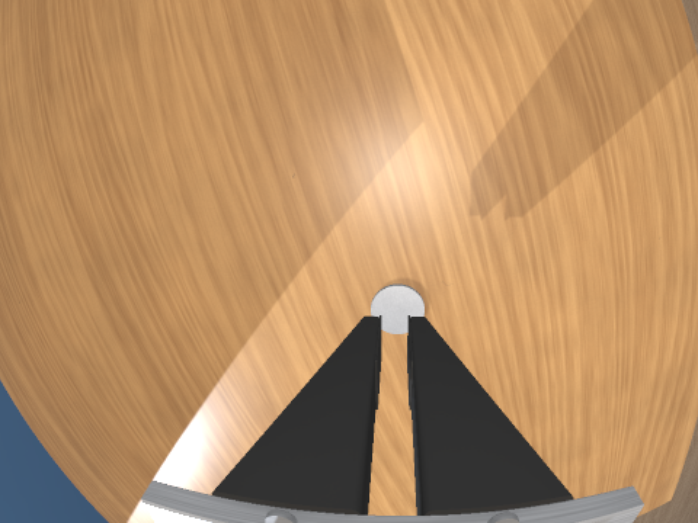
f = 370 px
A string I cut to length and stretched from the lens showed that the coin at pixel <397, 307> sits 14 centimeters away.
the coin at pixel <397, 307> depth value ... 14 centimeters
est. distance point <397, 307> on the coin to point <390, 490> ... 11.3 centimeters
